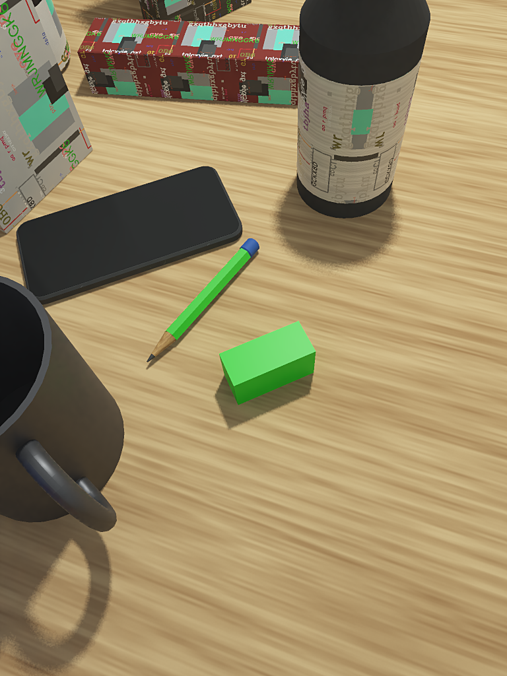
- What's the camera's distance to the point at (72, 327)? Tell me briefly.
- 34.3 centimeters, roughly.
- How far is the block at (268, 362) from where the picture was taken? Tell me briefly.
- Depth: 29.1 centimeters.
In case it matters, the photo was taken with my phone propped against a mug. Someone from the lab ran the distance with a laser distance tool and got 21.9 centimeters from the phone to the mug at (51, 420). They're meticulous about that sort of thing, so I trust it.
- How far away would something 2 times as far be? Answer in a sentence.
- That would be 43.8 centimeters.
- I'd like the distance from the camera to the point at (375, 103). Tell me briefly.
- 29.2 centimeters from the camera.
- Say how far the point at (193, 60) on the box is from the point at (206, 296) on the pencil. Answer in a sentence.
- I get 20.4 centimeters.
